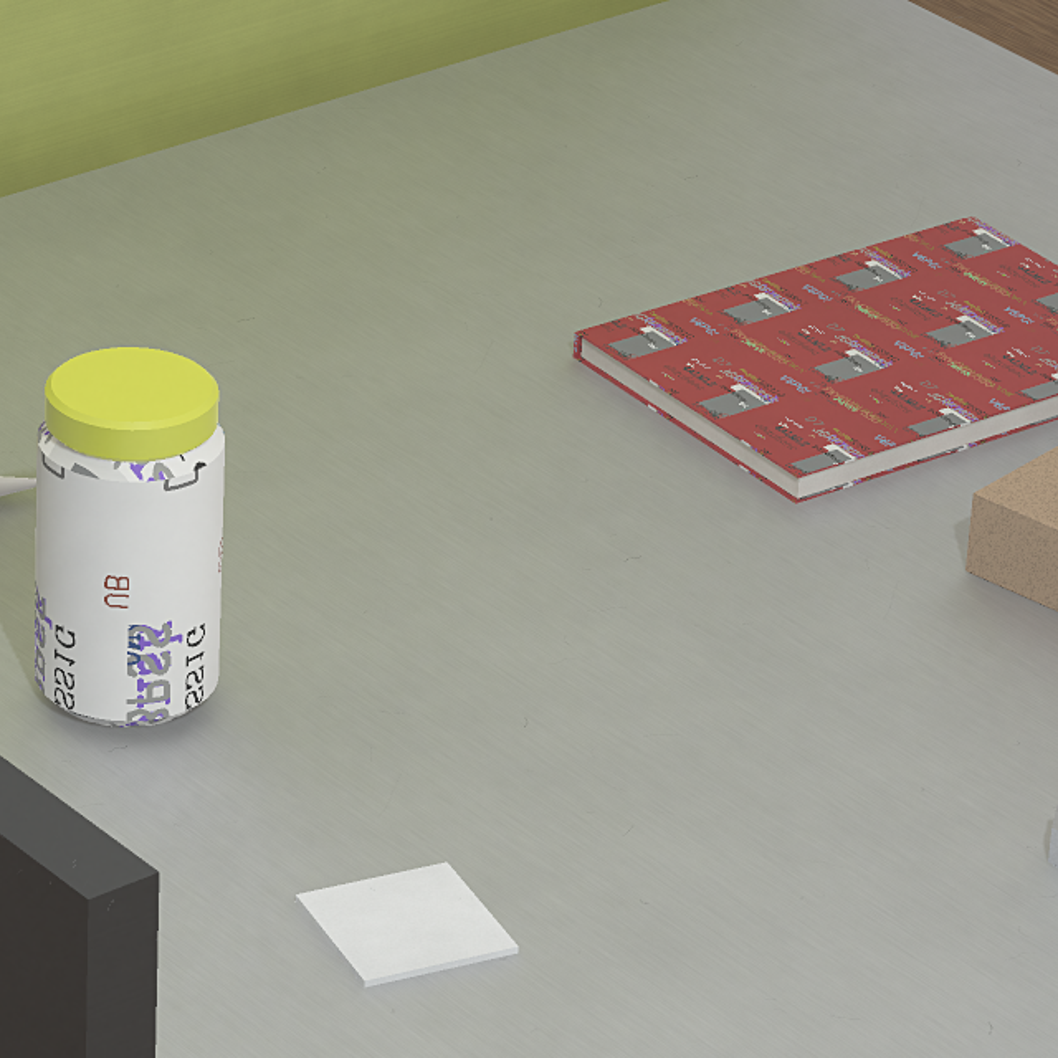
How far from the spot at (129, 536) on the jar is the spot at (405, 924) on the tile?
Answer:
Around 0.17 m, point to point.
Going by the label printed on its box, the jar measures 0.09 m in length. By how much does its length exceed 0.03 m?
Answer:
That comes to 0.06 m.
